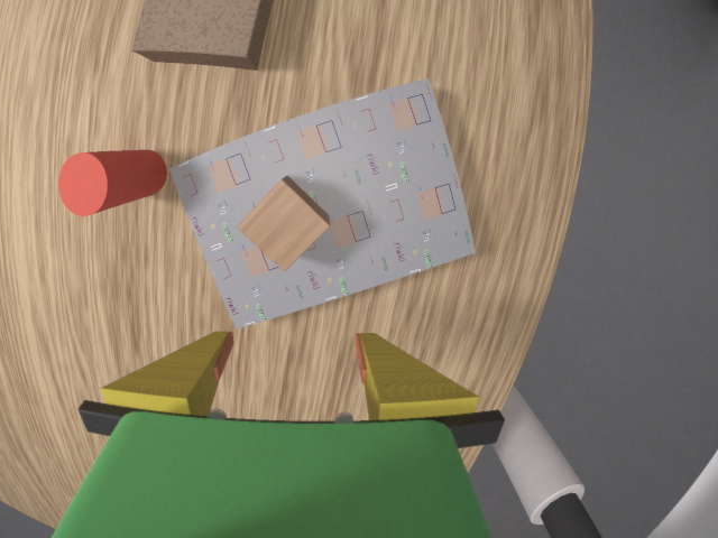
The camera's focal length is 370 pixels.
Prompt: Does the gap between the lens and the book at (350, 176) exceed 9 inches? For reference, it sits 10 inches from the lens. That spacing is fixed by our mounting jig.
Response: Yes.

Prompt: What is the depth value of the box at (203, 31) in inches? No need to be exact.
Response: 8 inches.

